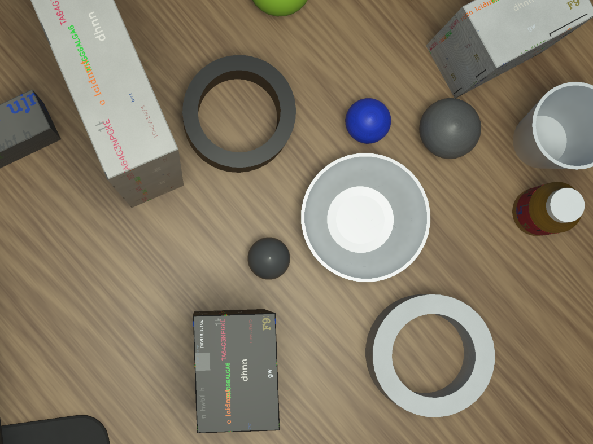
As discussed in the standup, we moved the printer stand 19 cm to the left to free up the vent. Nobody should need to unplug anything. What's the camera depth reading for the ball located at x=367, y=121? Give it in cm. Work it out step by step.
Real size: about 4.2 cm
Endpoints: (345, 121), (391, 121)
Apparent size = 391 - 345 = 46 px
Focal length: about 1200 px
Distance = focal length * real size / apparent size = 1200 * 4.2 / 46 = 109.6 cm
